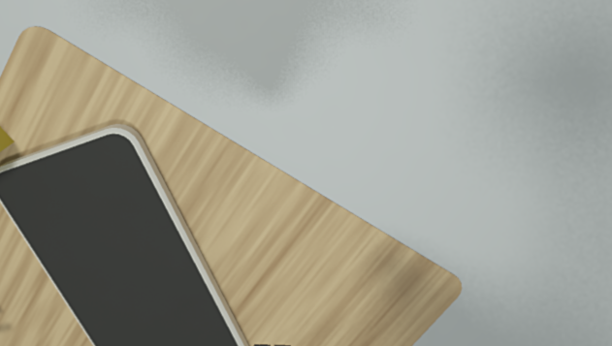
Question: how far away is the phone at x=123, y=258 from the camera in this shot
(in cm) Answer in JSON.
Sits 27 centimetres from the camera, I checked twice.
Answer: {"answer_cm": 27}

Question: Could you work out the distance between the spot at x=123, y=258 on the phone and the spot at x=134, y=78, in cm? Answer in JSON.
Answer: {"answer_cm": 8.9}

